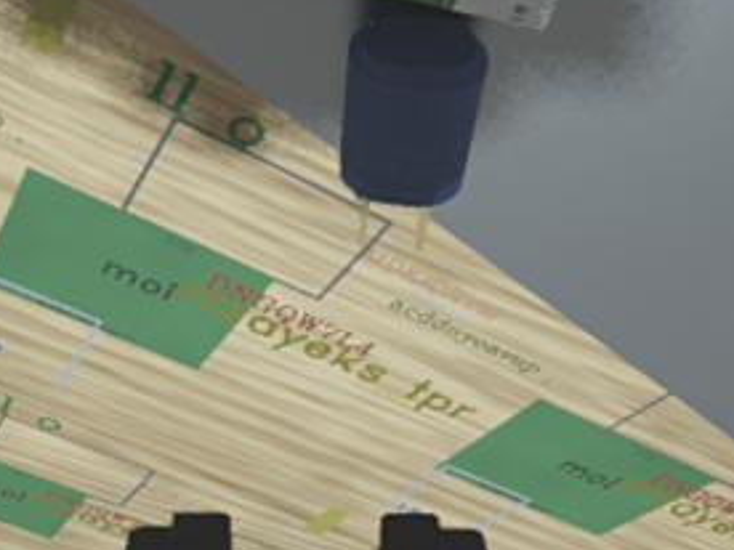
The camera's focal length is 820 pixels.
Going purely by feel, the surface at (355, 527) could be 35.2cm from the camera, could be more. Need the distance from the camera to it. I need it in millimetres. Close to 320 millimeters.
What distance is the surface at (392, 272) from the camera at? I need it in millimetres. Roughly 212 millimeters from the viewpoint.
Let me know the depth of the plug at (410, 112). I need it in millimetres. About 145 millimeters from the camera.
